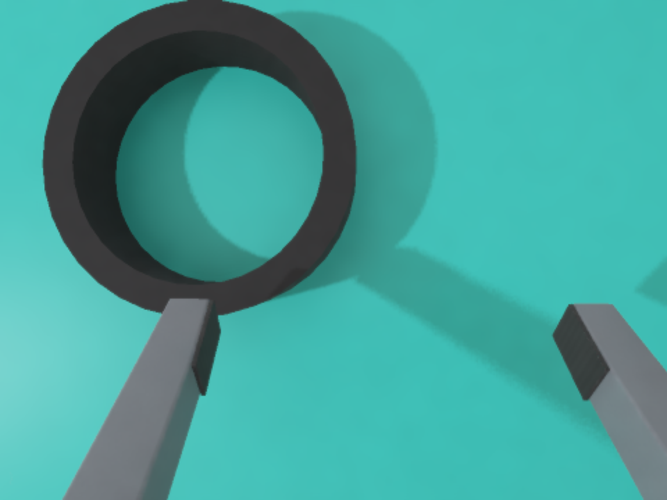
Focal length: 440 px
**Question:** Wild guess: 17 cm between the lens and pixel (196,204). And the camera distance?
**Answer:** 15.4 cm

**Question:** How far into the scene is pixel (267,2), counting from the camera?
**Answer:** 15.5 cm

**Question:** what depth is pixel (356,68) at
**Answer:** 15.2 cm

